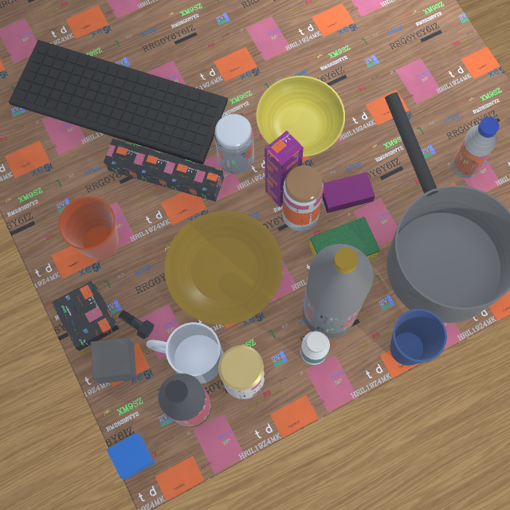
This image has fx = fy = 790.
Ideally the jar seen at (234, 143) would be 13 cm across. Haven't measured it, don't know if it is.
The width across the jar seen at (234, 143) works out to 6 cm.
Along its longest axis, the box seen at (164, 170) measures 20 cm.
